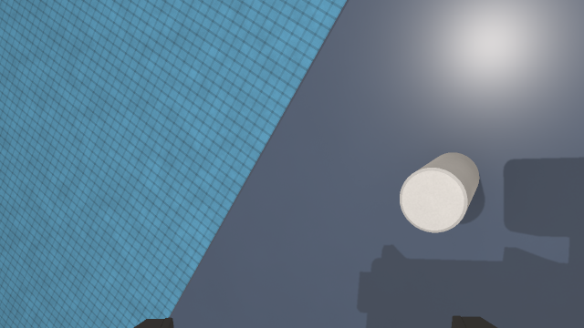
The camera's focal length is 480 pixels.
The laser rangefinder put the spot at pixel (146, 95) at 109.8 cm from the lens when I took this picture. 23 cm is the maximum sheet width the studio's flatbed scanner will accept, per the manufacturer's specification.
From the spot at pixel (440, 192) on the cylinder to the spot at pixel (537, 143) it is 6.1 cm.
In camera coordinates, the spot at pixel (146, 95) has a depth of 109.8 cm.
